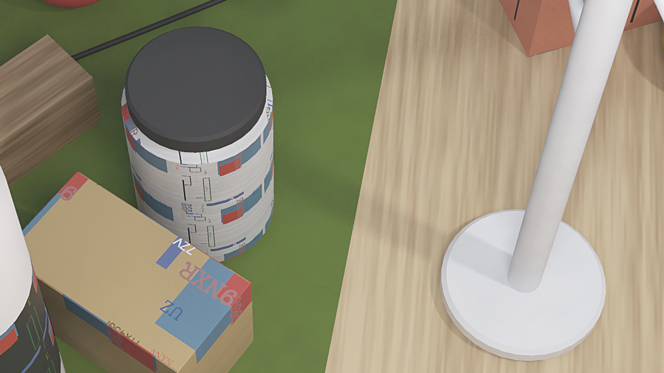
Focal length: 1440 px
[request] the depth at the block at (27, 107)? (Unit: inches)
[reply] The scene depth at the block at (27, 107) is 36.6 in.
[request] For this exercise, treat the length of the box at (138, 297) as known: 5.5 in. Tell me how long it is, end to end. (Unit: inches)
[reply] The true length of the box at (138, 297), not its pixel size, is 5.5 in.
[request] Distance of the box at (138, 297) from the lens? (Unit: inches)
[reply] The z-distance from the camera to the box at (138, 297) is 30.3 in.
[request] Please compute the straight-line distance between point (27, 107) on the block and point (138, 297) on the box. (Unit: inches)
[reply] Measured point to point, point (27, 107) on the block and point (138, 297) on the box are 6.4 in apart.
